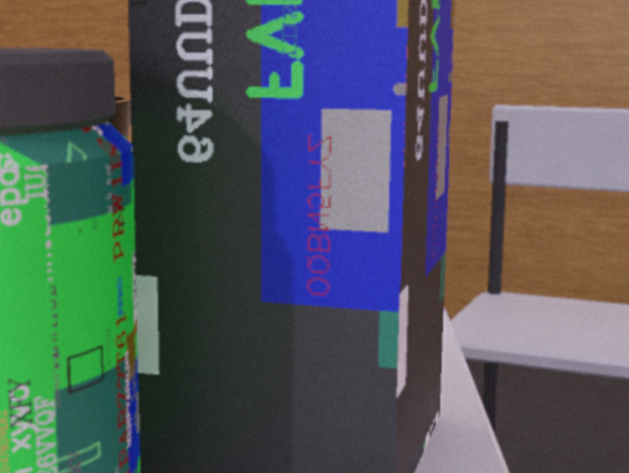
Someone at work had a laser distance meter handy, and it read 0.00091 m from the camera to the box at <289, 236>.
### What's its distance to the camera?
About 0.25 m, going by the photo. Is 0.00091 m a typo?

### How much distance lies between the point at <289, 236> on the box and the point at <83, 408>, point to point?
0.064 m

